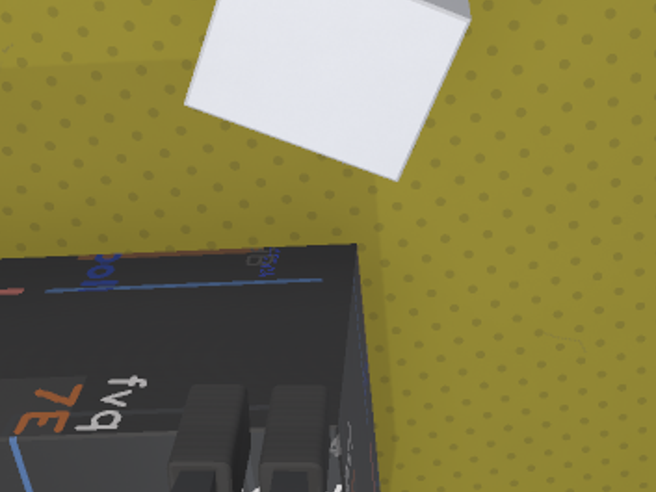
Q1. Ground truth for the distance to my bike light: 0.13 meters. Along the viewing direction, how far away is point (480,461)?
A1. 0.387 meters

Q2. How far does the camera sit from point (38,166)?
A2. 0.331 meters

